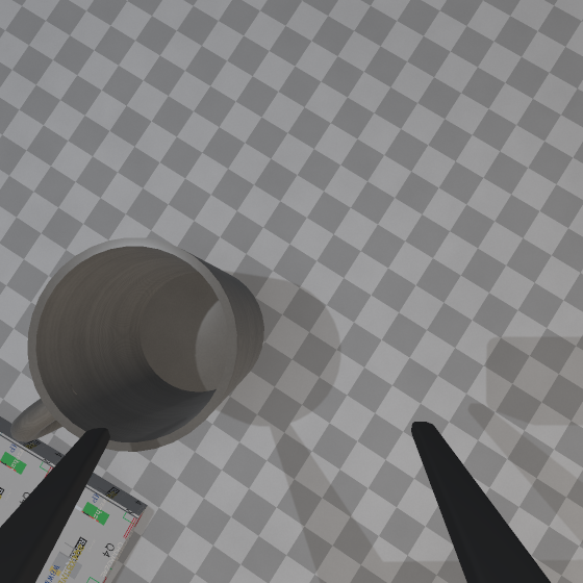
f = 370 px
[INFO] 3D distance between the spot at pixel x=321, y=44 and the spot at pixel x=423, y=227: 12.3 centimeters
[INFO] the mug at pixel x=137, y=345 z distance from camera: 20.3 centimeters
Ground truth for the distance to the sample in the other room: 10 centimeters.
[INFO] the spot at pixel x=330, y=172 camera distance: 21.4 centimeters
